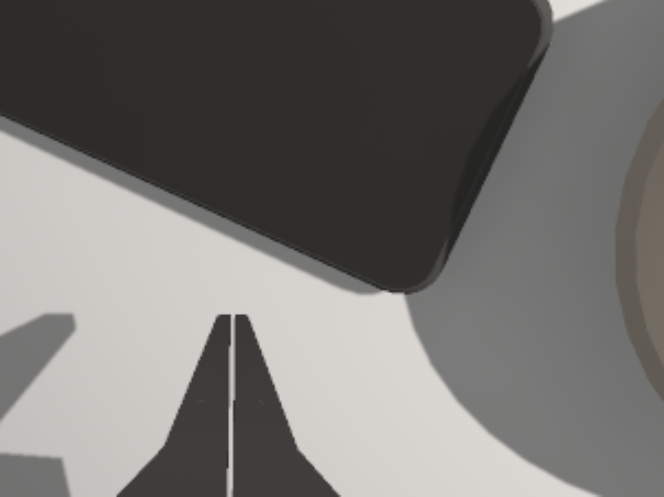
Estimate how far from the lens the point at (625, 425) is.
180 mm.
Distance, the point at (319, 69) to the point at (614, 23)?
54 mm.
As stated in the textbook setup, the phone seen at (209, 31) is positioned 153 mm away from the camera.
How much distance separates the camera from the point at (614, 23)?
144 mm.
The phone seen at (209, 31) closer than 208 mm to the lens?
Yes.
